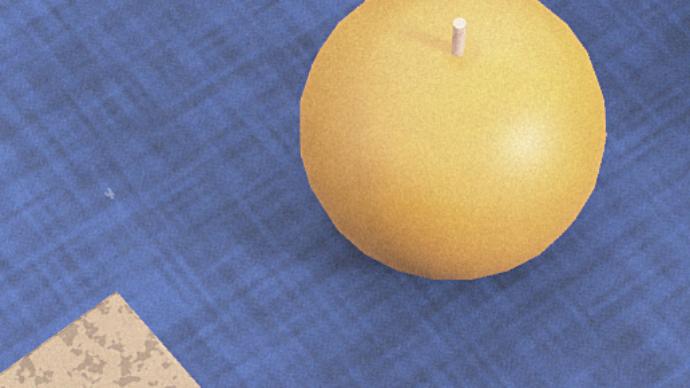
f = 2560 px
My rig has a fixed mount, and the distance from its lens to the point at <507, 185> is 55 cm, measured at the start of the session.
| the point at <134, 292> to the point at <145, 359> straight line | 11.1 cm |
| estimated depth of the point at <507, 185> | 55 cm |
